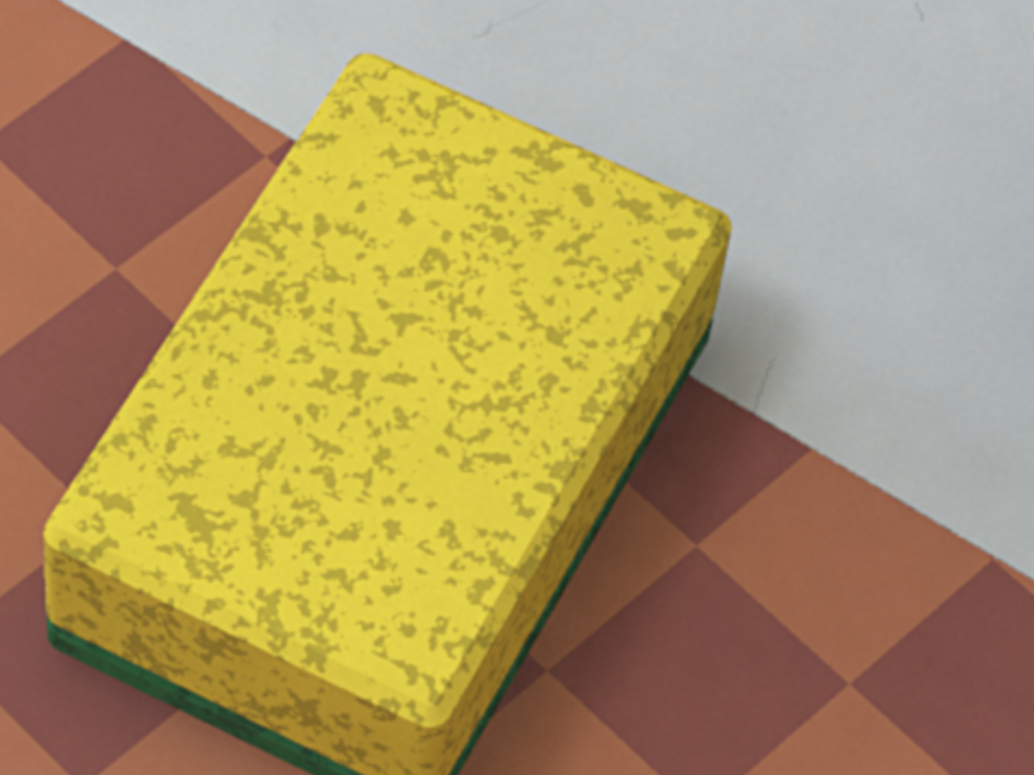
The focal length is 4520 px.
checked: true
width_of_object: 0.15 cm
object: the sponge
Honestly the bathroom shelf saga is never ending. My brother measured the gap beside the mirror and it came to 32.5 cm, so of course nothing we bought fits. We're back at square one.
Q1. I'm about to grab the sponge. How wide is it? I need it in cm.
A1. 0.15 cm can't be right. It looks like about 6.2 cm.

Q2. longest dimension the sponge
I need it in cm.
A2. 9.2 cm

